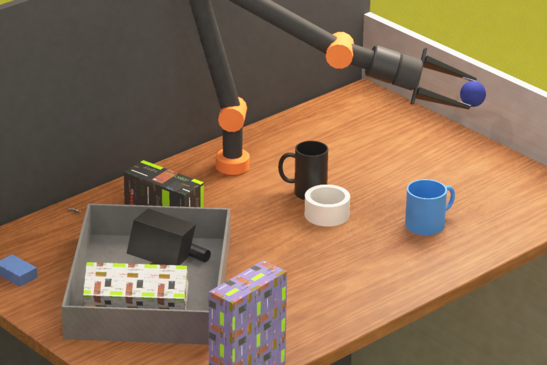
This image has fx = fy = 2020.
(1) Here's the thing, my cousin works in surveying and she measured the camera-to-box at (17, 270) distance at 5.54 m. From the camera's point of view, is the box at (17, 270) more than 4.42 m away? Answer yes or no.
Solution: Yes.
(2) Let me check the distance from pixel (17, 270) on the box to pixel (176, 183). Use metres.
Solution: 0.55
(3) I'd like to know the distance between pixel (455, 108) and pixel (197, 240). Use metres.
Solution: 1.09
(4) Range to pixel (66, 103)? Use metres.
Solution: 5.83
